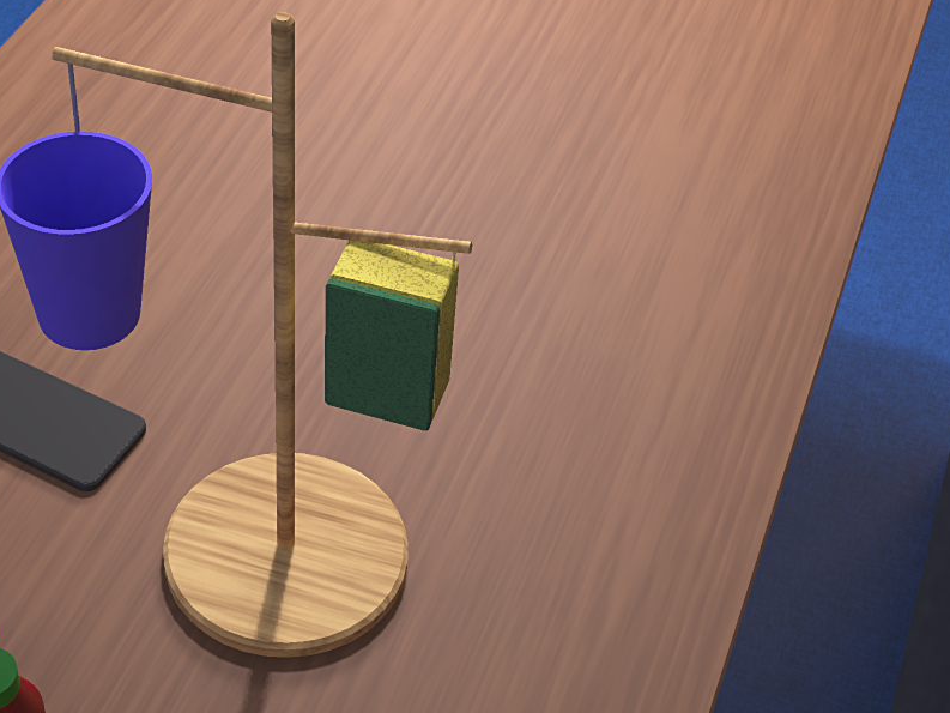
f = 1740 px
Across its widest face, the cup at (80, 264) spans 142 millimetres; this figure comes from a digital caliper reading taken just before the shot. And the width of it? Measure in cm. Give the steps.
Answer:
True size = 14.2 cm, as given
So the width is 14.2 cm.
